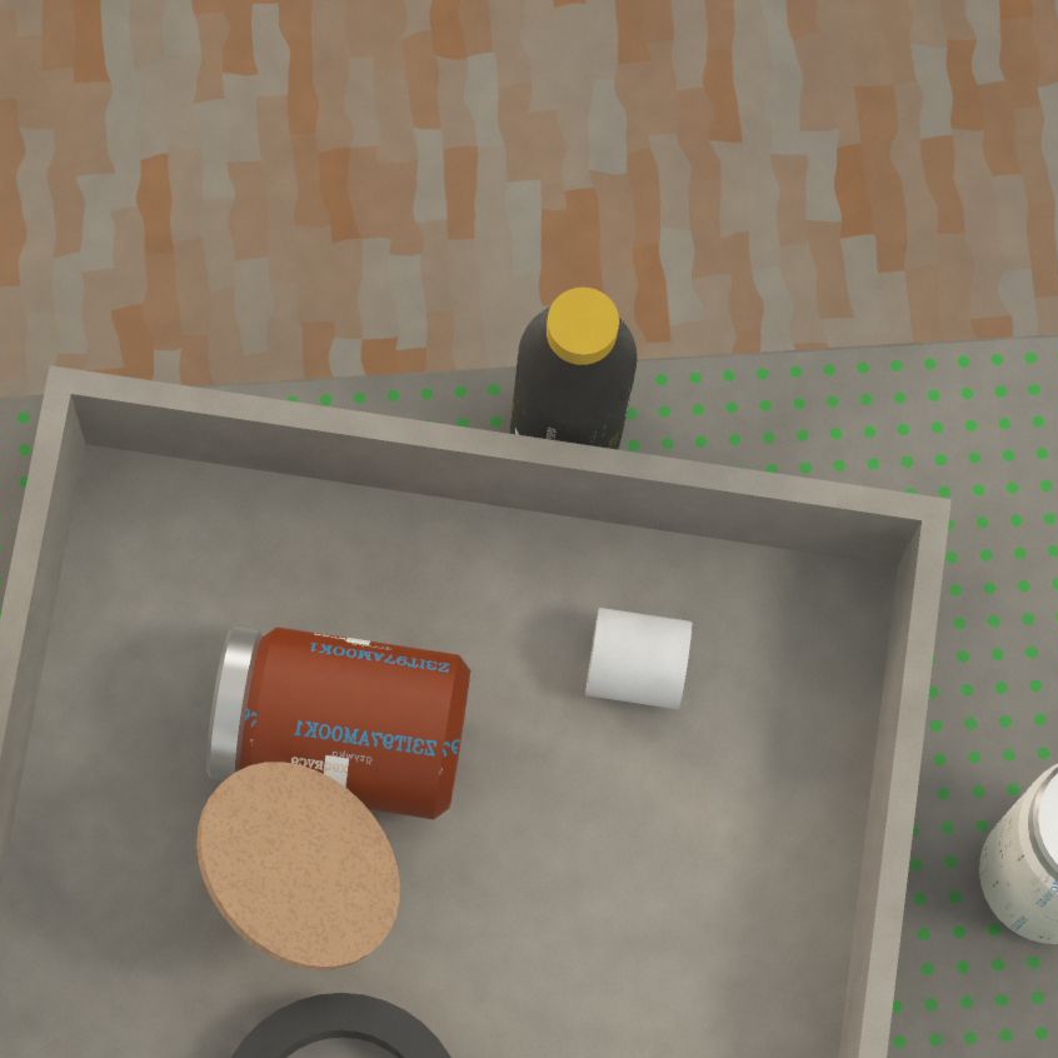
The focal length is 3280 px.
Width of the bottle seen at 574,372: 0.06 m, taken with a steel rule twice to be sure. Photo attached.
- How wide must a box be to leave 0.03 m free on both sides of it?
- 0.12 m
